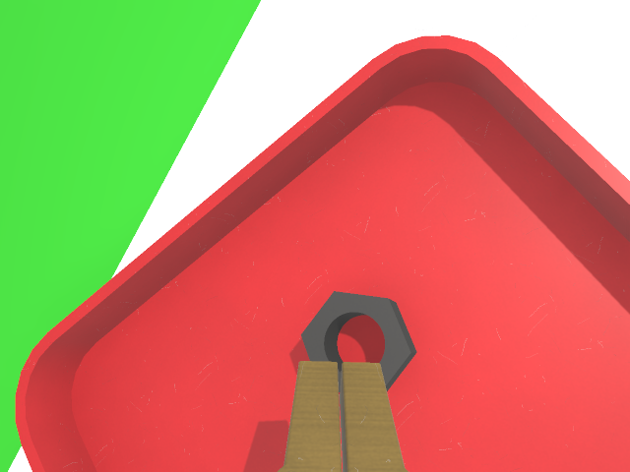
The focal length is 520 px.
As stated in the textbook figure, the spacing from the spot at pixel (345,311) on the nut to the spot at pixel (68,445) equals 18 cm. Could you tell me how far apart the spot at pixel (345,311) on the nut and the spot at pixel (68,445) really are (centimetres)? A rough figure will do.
18 cm
